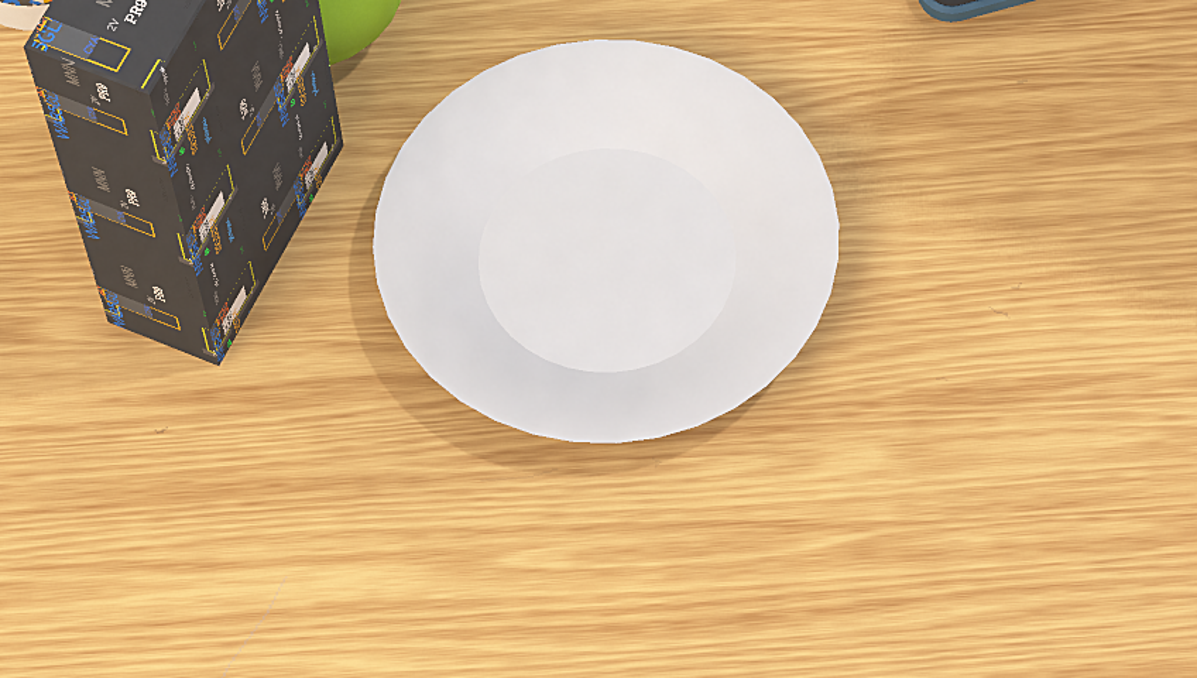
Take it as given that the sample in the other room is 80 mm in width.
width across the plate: 147 mm
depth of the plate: 1164 mm
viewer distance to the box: 1053 mm
